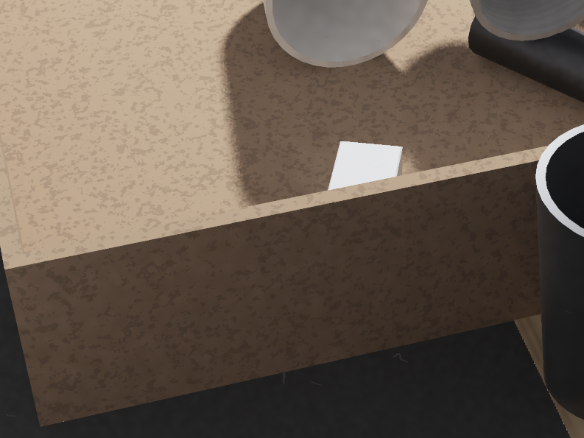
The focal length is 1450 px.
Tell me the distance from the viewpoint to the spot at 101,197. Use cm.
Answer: Its depth is about 58.5 cm.
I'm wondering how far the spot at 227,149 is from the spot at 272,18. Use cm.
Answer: Just about 6.1 cm.
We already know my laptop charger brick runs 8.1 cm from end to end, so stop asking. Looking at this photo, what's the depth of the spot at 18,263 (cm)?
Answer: Roughly 45.2 cm from the viewpoint.
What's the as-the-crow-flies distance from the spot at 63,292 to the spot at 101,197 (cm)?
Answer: Around 12.6 cm, point to point.
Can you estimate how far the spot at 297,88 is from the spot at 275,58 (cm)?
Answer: Roughly 2.5 cm in a straight line.
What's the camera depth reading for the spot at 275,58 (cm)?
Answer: Close to 65.3 cm.
